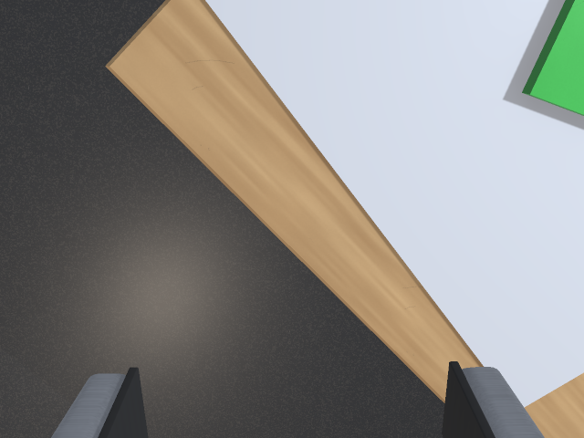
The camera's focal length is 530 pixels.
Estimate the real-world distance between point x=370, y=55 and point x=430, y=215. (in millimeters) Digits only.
85

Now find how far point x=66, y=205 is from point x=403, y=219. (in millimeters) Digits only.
1139

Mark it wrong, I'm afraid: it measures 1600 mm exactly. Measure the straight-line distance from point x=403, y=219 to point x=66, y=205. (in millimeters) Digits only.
1600

